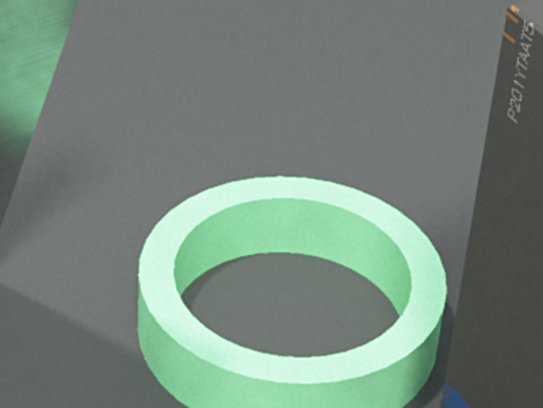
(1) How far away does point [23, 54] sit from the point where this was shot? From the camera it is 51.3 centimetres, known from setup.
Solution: 51.3 centimetres.
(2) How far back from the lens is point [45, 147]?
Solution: That's 69.4 centimetres.
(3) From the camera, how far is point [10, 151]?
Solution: That's 56.1 centimetres.
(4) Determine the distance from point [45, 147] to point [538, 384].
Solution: I get 26.2 centimetres.
